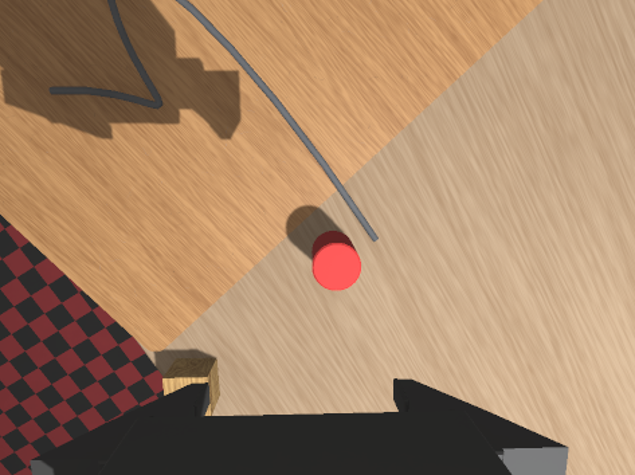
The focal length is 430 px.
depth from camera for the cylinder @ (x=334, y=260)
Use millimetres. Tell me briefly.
About 310 millimeters.
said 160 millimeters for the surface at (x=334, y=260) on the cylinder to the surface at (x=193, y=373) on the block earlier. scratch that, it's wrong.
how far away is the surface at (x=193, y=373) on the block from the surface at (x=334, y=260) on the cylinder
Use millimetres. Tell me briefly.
Close to 157 millimeters.
